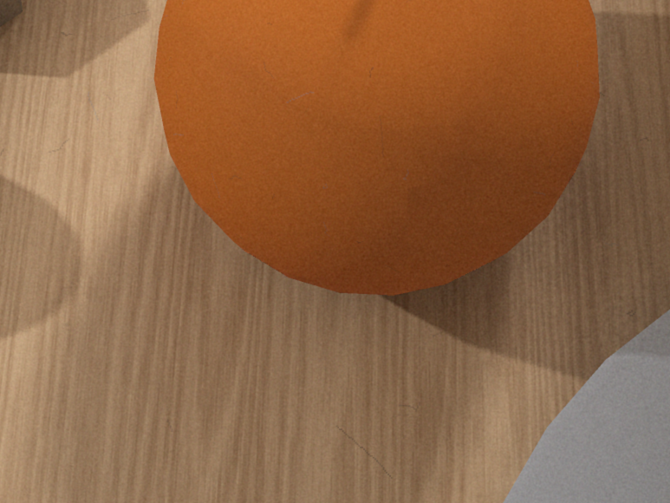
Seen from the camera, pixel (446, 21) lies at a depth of 201 millimeters.
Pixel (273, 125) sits 204 millimeters from the camera.
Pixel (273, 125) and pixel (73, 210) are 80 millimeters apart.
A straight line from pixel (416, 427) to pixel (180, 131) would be 78 millimeters long.
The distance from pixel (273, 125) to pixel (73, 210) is 80 millimeters.
